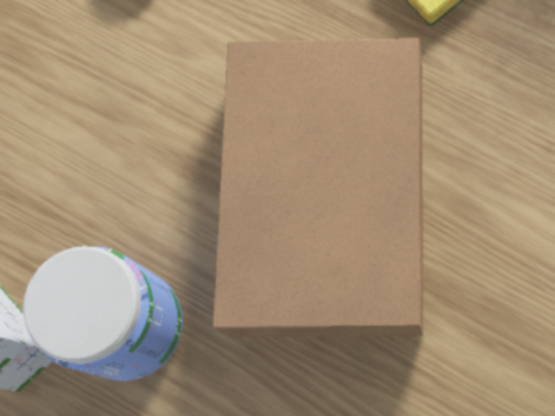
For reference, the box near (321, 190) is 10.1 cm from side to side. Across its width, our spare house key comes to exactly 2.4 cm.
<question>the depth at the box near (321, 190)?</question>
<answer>58.3 cm</answer>
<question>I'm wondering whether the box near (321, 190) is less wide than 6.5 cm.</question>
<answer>no</answer>
